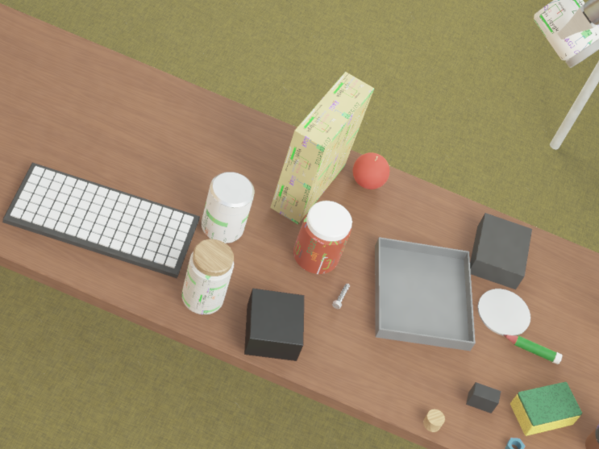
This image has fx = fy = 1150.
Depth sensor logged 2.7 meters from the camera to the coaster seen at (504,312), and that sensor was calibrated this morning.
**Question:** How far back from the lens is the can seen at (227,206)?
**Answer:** 2.54 meters.

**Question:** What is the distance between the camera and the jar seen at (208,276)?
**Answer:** 2.41 meters.

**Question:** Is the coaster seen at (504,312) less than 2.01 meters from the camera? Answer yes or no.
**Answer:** No.

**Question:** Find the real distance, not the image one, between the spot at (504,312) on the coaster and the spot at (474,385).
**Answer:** 0.26 meters.

